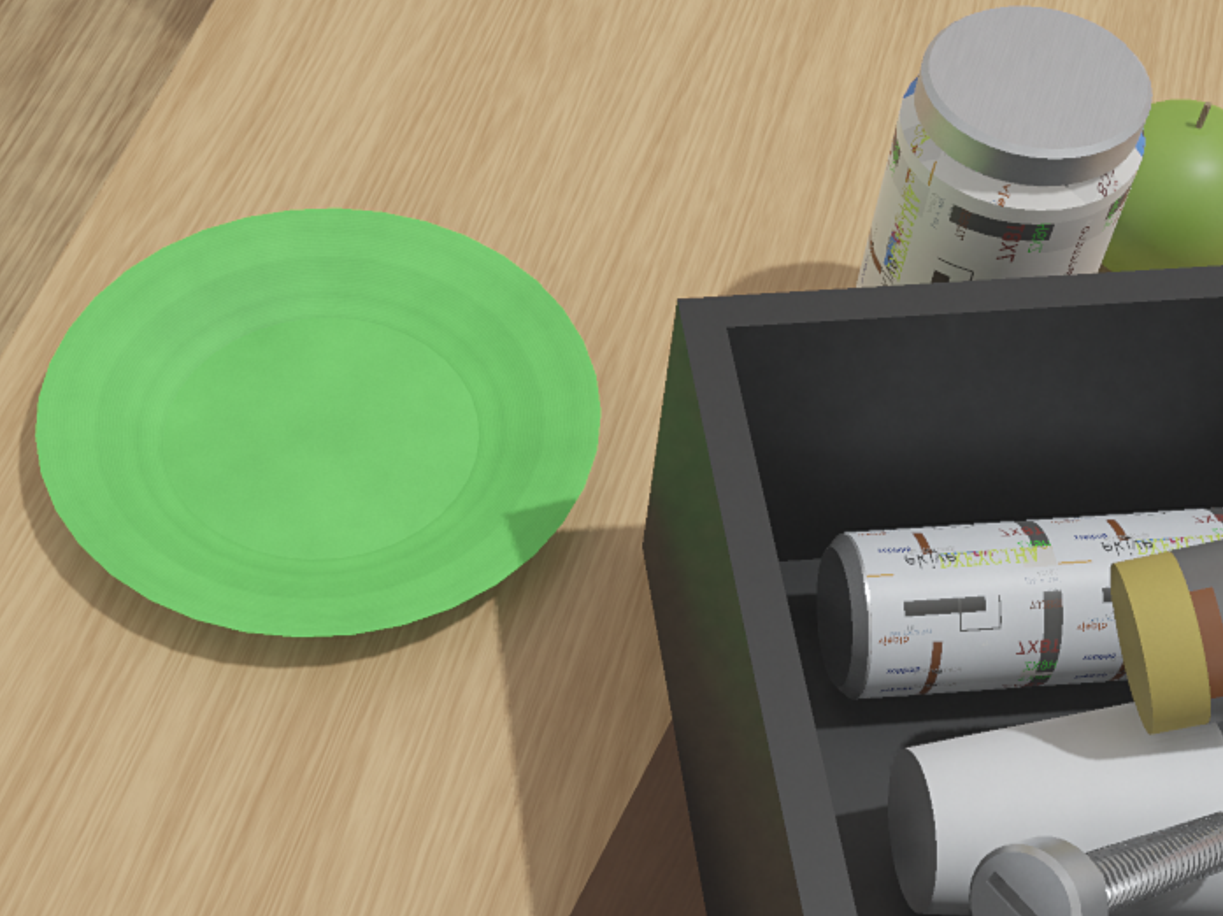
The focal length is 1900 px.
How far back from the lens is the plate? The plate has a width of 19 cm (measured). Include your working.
Real size = 19.0 cm (as stated)
Endpoints: (37, 422), (599, 422)
Size in pixels = 599 − 37 = 562 px
Distance = focal length × real size ÷ size in pixels = 1900 × 19.0 ÷ 562 = 64.2 cm
